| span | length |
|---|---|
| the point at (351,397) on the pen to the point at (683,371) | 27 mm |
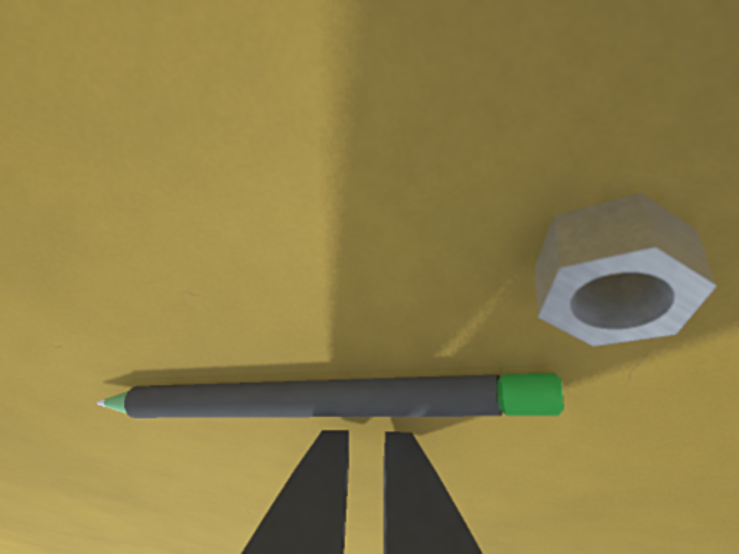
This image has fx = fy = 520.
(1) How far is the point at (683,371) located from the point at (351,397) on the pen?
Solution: 27 mm
